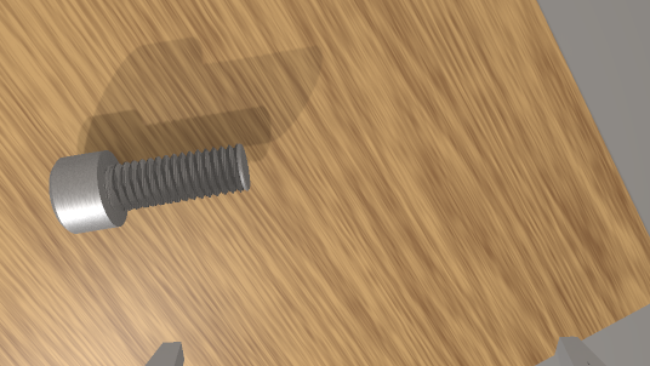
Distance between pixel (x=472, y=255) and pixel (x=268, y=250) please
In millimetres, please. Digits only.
92

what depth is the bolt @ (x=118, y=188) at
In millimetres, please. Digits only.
229

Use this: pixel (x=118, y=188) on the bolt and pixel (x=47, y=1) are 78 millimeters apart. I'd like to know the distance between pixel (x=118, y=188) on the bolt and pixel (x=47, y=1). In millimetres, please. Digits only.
78

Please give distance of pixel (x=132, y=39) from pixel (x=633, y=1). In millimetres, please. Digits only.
203

